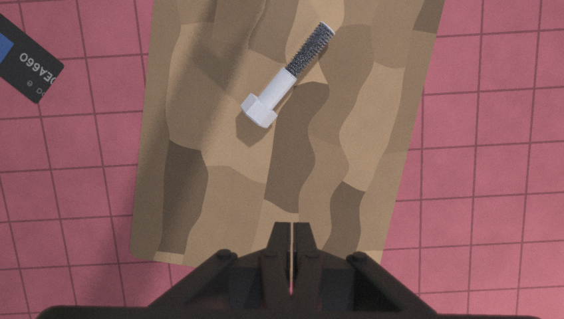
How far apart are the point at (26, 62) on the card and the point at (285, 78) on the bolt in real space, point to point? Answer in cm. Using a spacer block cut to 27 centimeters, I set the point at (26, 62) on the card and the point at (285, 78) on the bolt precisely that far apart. Based on your figure, 27 centimeters.
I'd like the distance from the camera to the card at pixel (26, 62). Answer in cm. The depth is 42.8 centimeters.
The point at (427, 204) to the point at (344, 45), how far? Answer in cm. I get 19.8 centimeters.
